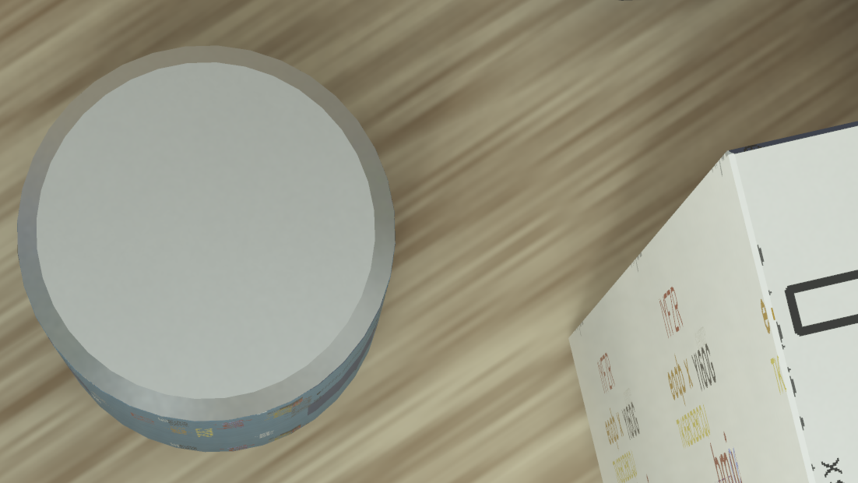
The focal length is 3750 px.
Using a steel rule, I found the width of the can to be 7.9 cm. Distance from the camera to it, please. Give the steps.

Real span = 7.9 cm (from the question)
Opposite edges: (53, 345), (372, 145)
Apparent span = sqrt((372 - 53)**2 + (345 - 145)**2) = 377 px
Depth = focal length * real span / apparent span = 3750 * 7.9 / 377 = 78.6 cm
